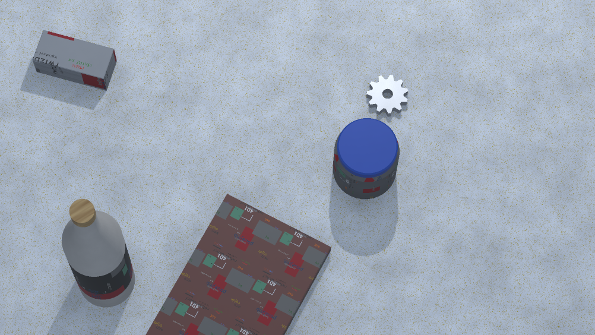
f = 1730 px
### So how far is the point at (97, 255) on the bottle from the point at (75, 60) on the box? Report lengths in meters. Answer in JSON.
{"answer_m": 0.37}

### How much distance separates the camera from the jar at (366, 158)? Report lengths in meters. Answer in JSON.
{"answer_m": 2.27}

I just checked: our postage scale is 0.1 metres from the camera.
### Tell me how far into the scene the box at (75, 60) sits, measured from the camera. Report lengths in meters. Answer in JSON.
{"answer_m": 2.37}

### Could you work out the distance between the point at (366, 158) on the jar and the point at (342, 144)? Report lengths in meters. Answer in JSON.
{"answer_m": 0.04}

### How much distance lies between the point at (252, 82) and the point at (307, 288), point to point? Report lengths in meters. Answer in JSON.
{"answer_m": 0.31}

